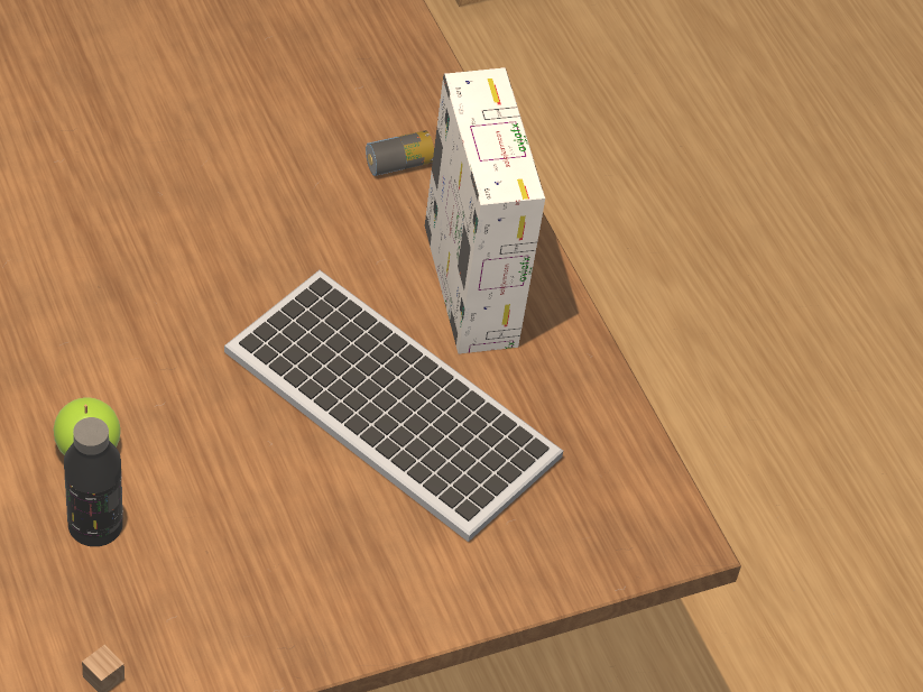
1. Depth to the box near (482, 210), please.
Somewhere near 2.12 metres.
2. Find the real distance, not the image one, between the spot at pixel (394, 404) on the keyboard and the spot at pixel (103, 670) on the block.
I'd say 0.39 metres.
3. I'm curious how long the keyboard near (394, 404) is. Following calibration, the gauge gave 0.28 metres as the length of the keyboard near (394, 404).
Based on your figure, 0.28 metres.
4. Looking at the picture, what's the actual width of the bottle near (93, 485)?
0.04 metres
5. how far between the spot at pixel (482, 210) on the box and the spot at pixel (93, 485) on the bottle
I get 0.39 metres.
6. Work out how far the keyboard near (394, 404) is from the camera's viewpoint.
2.09 metres.
